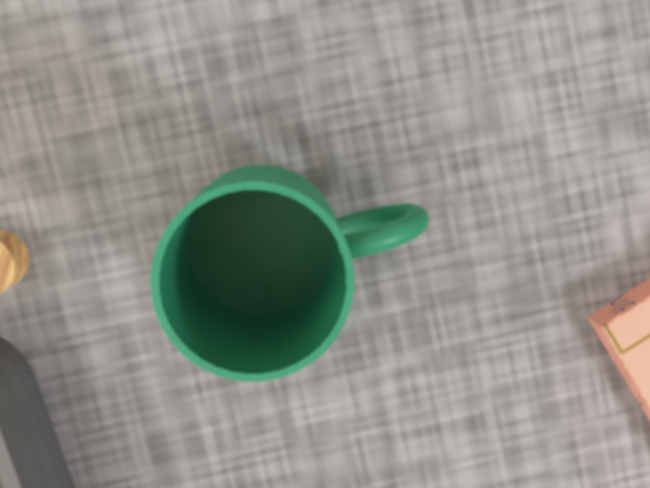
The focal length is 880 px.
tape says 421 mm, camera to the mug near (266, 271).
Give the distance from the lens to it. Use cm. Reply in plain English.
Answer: Measured from the camera, the mug near (266, 271) is 42.1 cm away.
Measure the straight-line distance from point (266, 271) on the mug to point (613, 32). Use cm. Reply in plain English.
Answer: In the real scene, point (266, 271) on the mug and point (613, 32) are separated by 20 cm, point to point.
